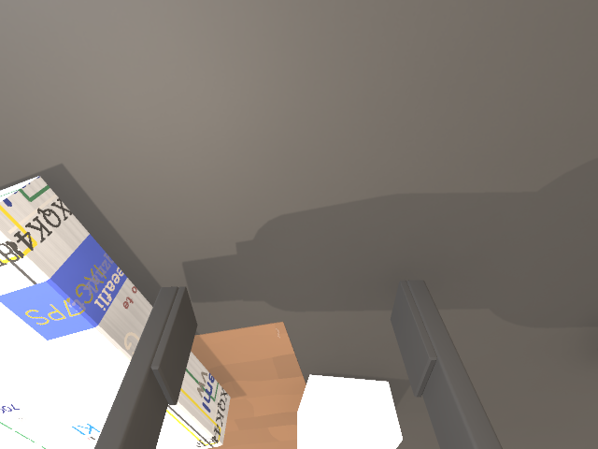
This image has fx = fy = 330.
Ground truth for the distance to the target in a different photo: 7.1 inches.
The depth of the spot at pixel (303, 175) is 3.8 inches.
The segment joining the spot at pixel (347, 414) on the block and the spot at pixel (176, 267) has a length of 3.7 inches.
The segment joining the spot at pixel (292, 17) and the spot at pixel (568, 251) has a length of 4.6 inches.
